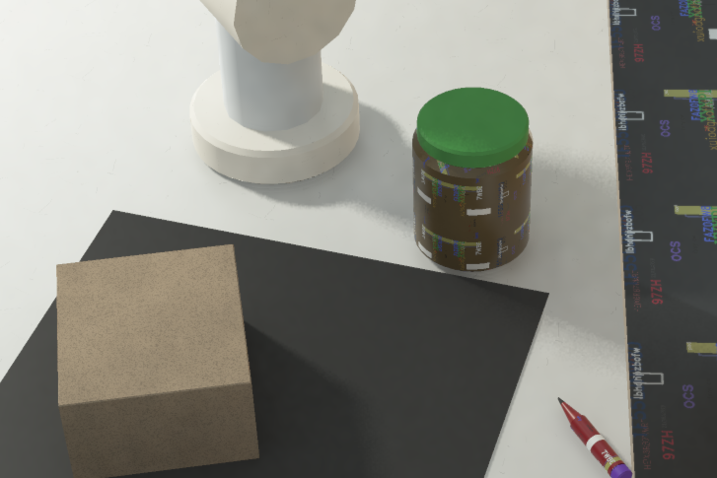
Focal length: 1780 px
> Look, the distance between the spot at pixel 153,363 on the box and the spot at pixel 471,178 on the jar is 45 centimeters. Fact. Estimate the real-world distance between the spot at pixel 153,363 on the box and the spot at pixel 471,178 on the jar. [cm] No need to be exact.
45
